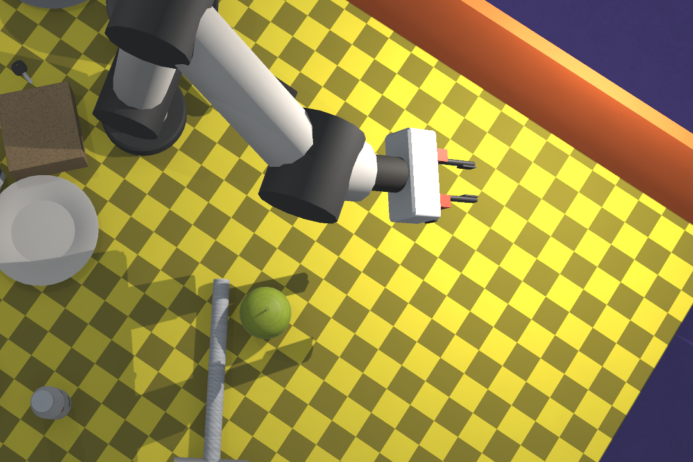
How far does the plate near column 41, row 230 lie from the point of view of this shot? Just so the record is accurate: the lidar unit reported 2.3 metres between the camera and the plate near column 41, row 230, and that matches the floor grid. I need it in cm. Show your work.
Distance from the camera ≈ 230.0 cm, as given
So the depth is 230.0 cm.
